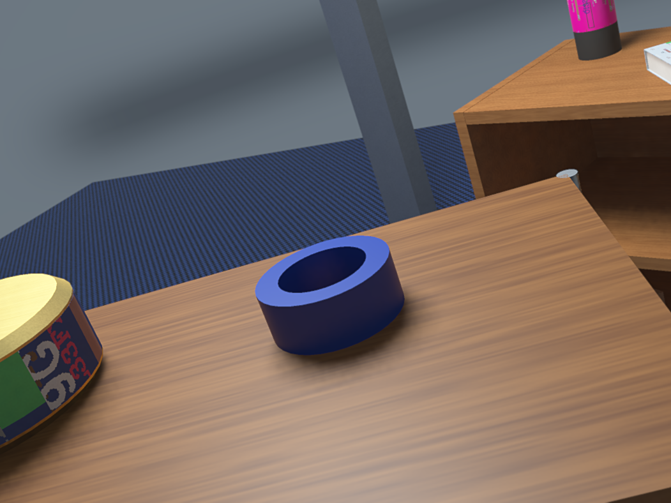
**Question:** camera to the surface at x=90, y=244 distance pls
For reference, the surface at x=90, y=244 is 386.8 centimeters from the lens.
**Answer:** 386.8 centimeters

